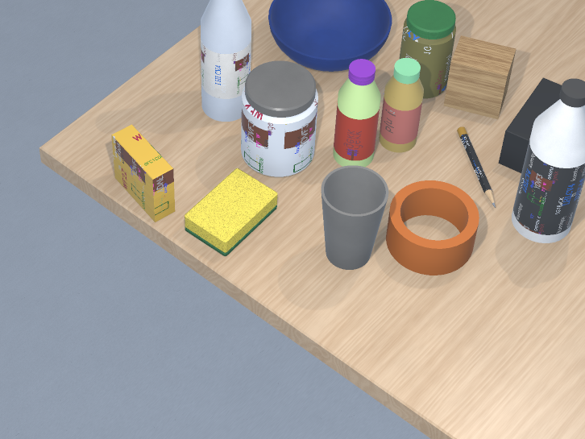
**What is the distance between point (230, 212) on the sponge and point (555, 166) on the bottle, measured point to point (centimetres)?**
36

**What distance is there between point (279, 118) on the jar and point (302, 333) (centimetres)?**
25

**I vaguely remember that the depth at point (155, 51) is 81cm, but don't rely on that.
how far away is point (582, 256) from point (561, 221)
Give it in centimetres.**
5

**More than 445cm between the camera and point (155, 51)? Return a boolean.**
False

